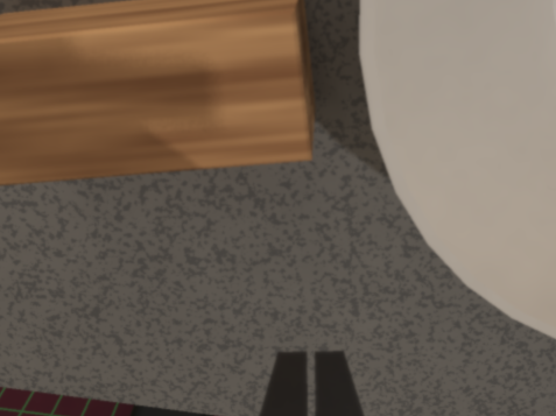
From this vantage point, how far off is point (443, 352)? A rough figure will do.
approx. 23 cm
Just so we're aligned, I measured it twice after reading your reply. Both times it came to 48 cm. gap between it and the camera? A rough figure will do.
48 cm
